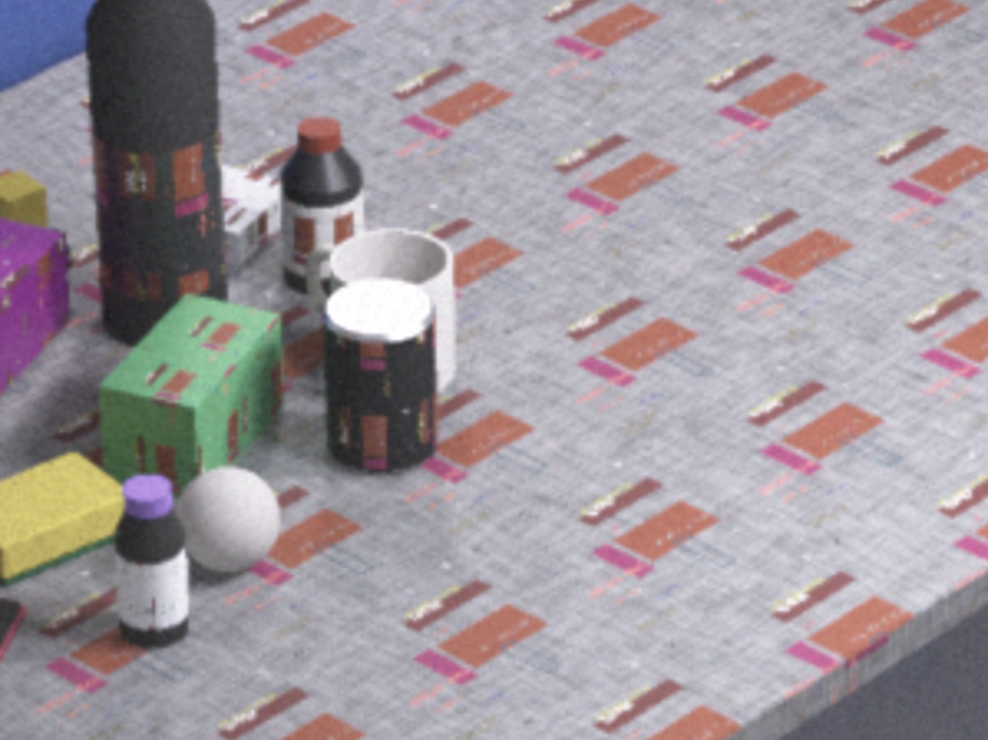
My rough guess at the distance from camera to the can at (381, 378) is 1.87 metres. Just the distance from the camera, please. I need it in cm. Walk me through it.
Actual size ≈ 12.6 cm
Opposite edges: (381, 282), (381, 474)
Size in the image = 474 − 282 = 192 px
Focal length ≈ 5530 px
Depth = focal length × actual size ÷ size in the image = 5530 × 12.6 ÷ 192 = 362.9 cm
